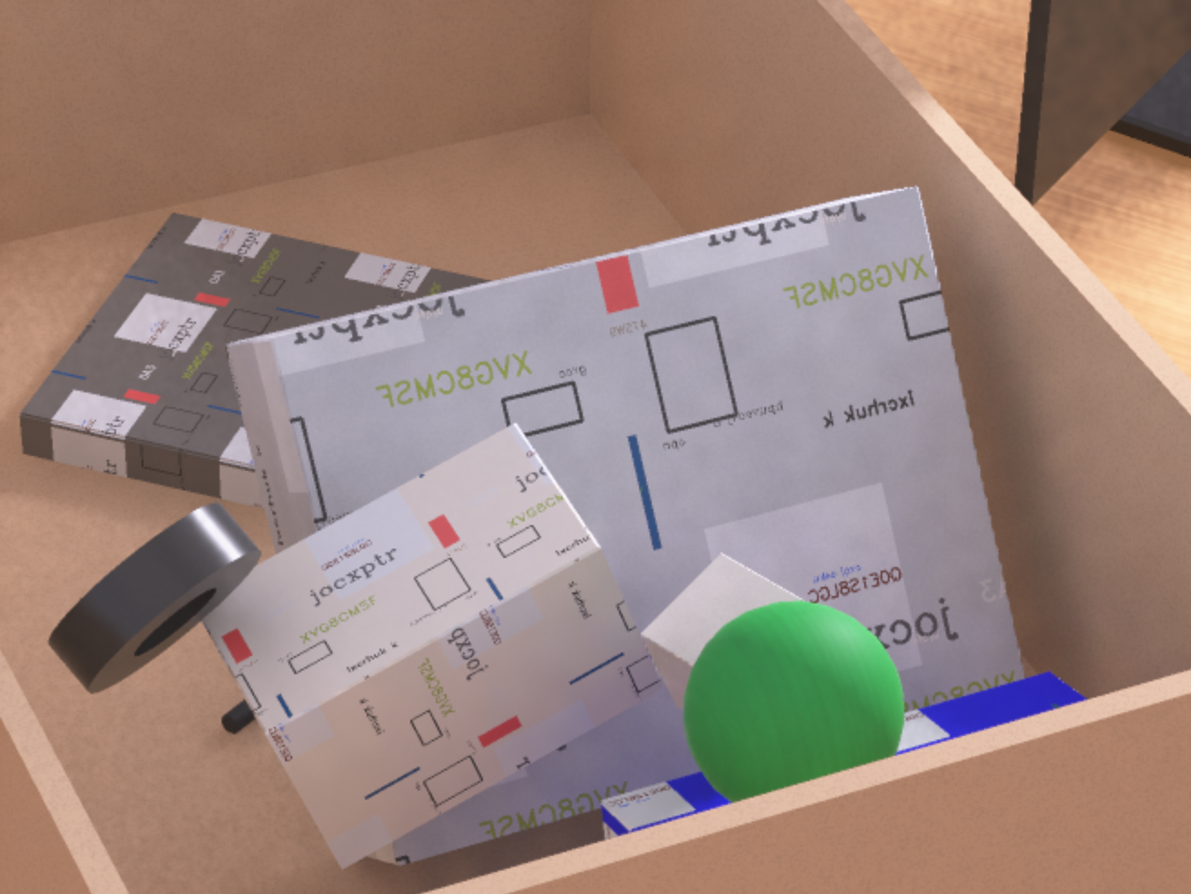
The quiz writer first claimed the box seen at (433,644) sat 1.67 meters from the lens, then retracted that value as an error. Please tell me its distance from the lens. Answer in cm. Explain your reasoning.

Physical span ≈ 11.5 cm
Edge pixels: (267, 735), (599, 548)
Span in the image = √((599 - 267)² + (735 - 548)²) = 381 px
Focal length ≈ 4240 px
Depth = focal length × physical span / span in the image = 4240 × 11.5 / 381 = 128.0 cm
